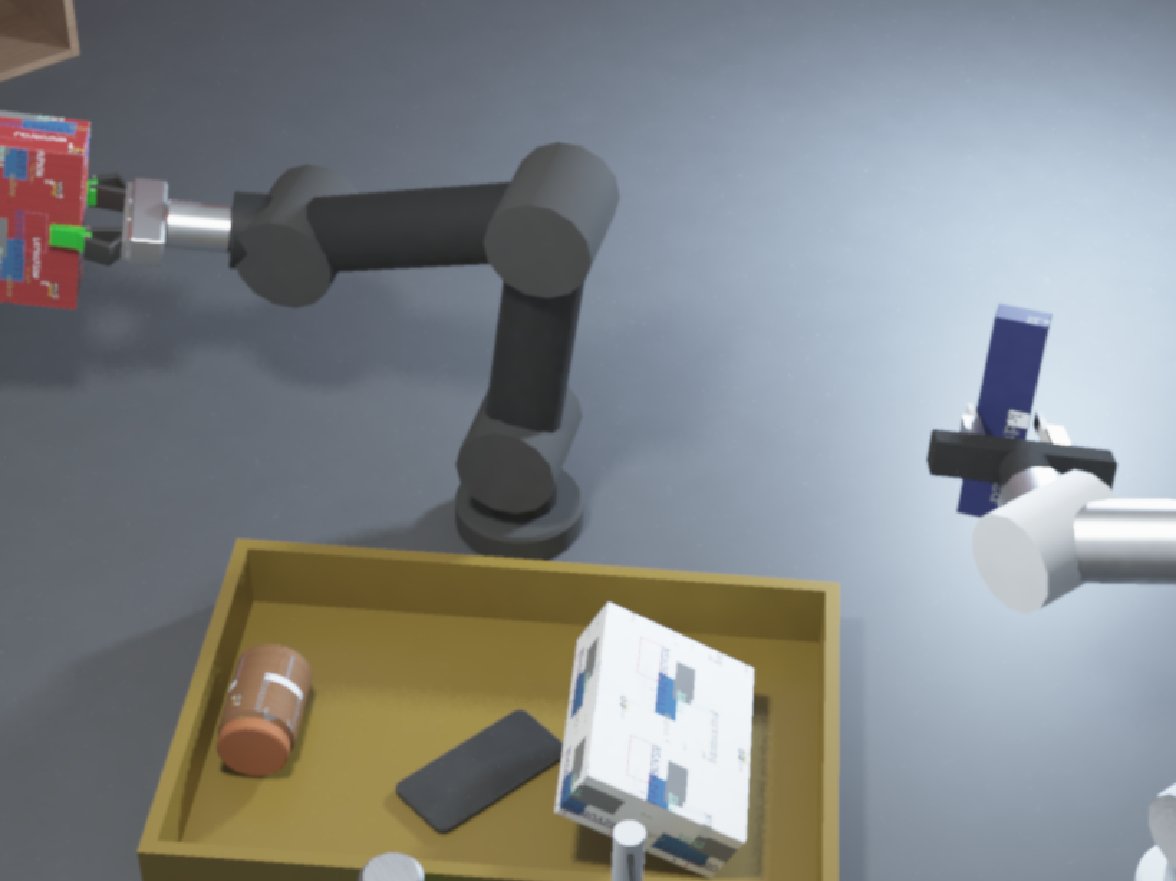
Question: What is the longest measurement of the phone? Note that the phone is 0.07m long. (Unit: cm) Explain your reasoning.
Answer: True span ≈ 7.0 cm (given)
There's nothing to calculate: the length is 7.0 cm.
